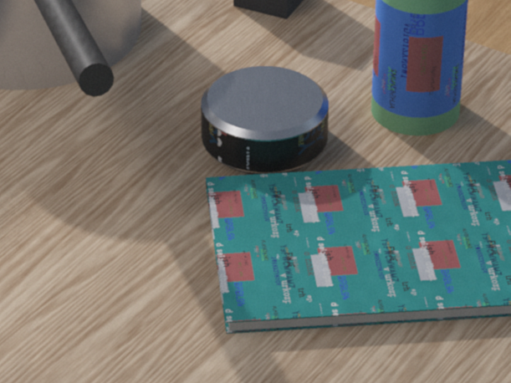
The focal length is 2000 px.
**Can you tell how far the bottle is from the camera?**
130 centimetres

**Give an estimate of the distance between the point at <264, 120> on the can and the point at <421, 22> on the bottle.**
12 centimetres

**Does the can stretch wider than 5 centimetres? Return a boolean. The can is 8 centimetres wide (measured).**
true

